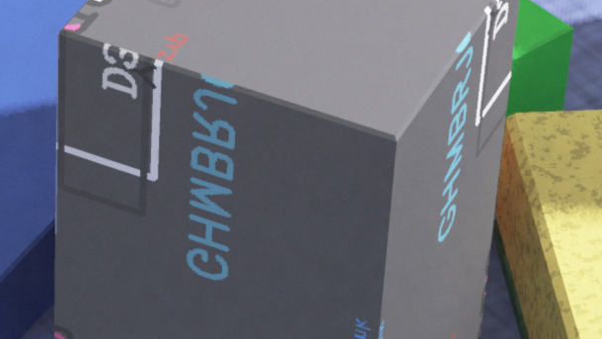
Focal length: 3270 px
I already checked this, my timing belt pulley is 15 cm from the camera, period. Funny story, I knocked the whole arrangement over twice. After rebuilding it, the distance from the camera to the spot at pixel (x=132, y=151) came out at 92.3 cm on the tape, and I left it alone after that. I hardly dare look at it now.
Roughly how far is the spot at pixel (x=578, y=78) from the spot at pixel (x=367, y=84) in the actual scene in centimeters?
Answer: approx. 30.4 cm
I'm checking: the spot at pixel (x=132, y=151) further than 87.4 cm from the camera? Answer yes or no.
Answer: yes
